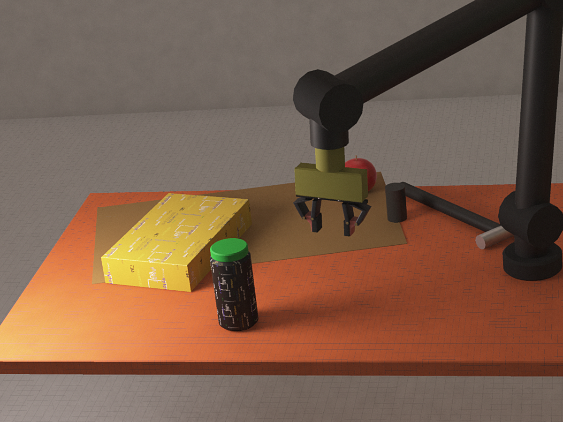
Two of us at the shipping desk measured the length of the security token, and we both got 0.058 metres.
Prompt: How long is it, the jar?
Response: 0.16 metres

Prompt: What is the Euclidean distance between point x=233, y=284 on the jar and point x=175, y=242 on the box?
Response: 0.29 metres

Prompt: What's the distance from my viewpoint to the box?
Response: 2.75 metres

